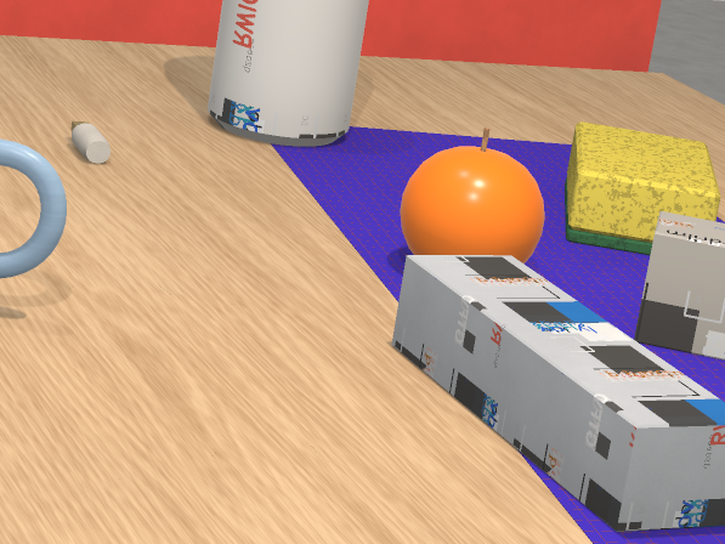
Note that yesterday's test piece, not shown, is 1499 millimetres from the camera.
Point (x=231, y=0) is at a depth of 1216 millimetres.
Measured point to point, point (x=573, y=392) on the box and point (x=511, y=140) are 497 millimetres apart.
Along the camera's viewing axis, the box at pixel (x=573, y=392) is 829 millimetres out.
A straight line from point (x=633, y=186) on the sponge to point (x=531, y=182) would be 106 millimetres long.
